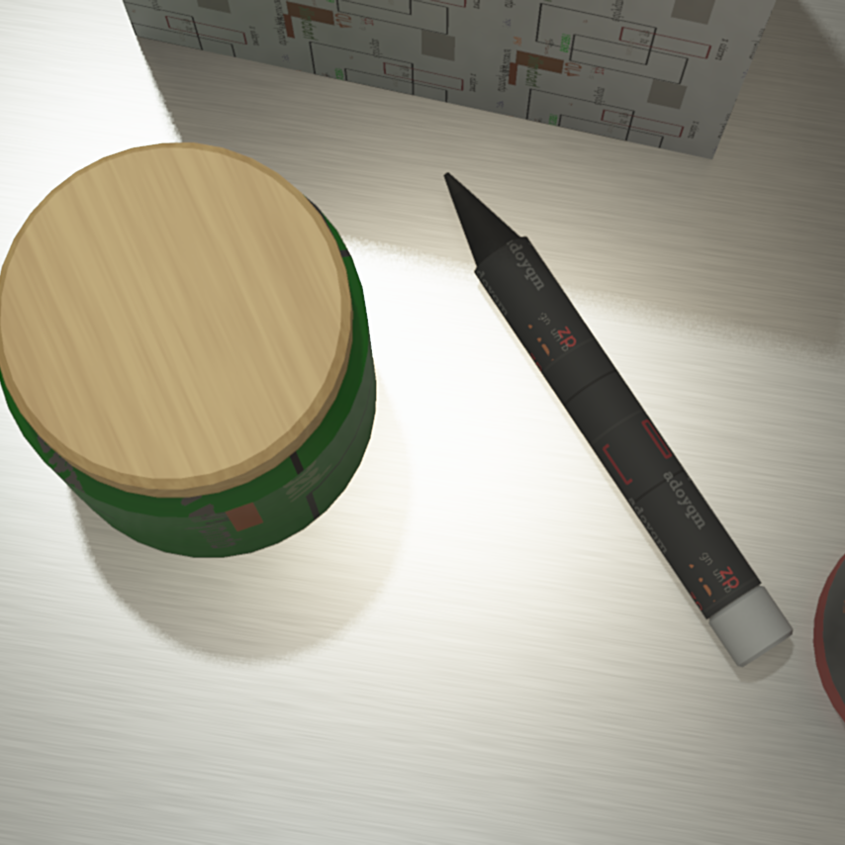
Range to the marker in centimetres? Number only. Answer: 55
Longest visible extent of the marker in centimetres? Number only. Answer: 14.6
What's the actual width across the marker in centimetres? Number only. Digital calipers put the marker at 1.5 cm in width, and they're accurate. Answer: 1.5
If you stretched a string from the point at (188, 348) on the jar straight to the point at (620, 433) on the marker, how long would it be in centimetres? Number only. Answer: 11.8
